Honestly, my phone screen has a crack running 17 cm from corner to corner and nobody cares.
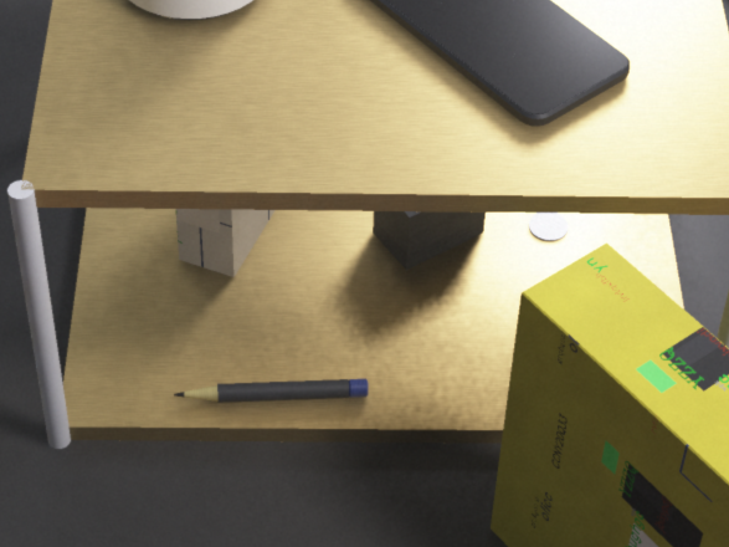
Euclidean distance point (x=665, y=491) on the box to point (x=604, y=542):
8 cm.
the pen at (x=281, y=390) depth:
105.2 cm.
